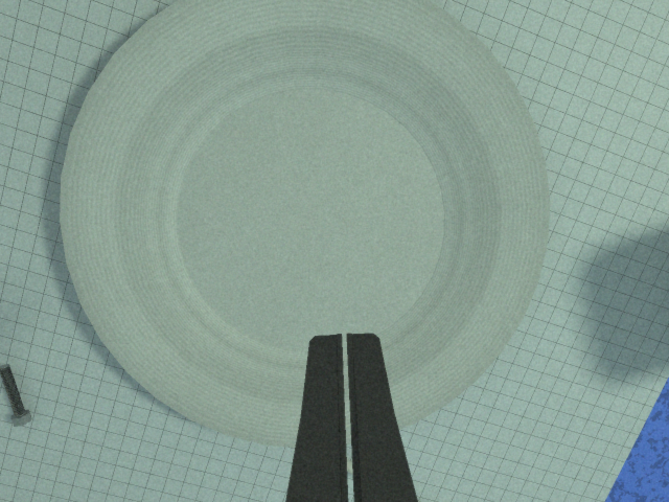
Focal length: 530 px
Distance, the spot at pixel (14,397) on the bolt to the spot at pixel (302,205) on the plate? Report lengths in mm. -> approx 168 millimeters
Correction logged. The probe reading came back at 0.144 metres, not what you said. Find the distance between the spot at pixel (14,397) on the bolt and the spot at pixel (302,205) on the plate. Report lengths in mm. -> Straight line: 144 millimeters.
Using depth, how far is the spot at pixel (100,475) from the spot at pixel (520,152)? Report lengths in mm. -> It comes to 226 millimeters.
